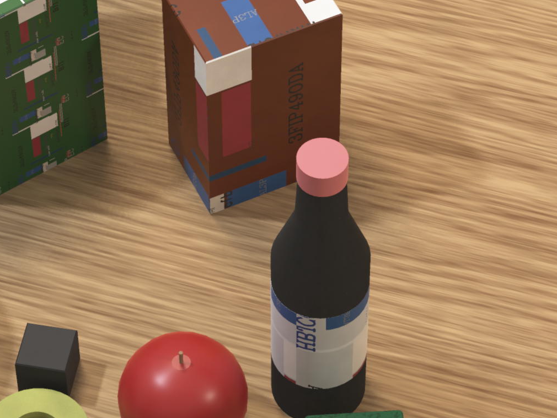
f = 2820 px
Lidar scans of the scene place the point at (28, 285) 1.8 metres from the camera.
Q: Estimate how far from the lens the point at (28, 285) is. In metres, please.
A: 1.8 metres
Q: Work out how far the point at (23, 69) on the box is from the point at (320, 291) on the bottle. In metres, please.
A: 0.3 metres
